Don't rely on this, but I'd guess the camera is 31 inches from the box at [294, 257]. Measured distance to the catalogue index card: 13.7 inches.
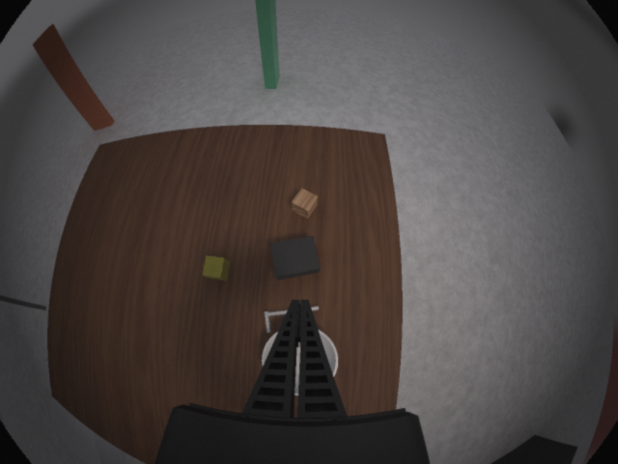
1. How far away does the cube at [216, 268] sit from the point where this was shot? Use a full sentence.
Seen from the camera, the cube at [216, 268] lies at a depth of 11.9 inches.
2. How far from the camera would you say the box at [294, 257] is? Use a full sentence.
The camera depth at the box at [294, 257] is 12.2 inches.
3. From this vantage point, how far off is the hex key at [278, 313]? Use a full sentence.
The hex key at [278, 313] is at a depth of 12.1 inches.
